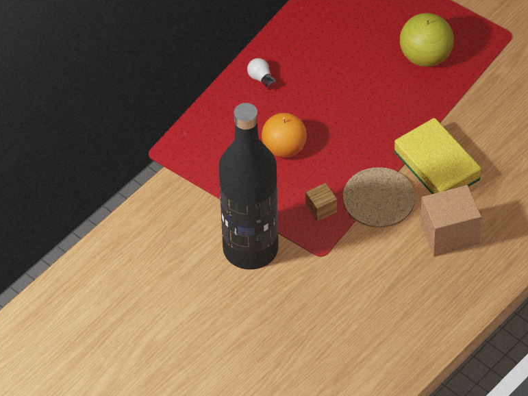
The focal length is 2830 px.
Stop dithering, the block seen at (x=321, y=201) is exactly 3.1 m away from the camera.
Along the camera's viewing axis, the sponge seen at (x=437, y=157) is 3.14 m out.
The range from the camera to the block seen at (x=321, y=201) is 3.1 m.
